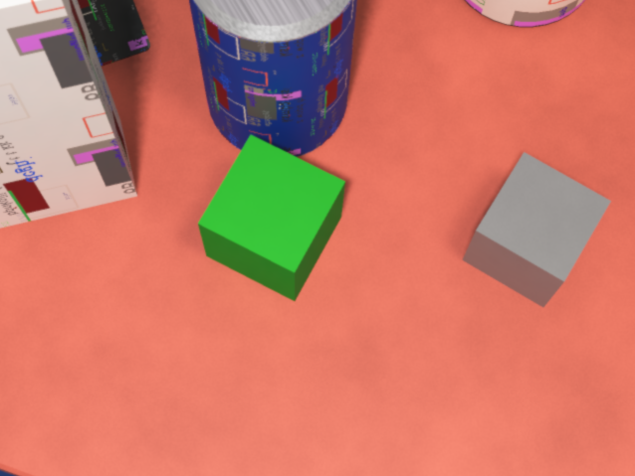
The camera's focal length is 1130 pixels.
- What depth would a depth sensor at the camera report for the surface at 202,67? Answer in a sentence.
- Seen from the camera, the surface at 202,67 lies at a depth of 47.9 centimeters.
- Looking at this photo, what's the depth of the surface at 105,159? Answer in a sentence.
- The range from the camera to the surface at 105,159 is 47.3 centimeters.
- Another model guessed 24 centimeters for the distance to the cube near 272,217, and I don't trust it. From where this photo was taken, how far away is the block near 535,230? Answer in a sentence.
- The range from the camera to the block near 535,230 is 47.4 centimeters.
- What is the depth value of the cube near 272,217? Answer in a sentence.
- Measured from the camera, the cube near 272,217 is 47 centimeters away.
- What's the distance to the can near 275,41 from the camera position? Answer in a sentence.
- The depth of the can near 275,41 is 41.5 centimeters.
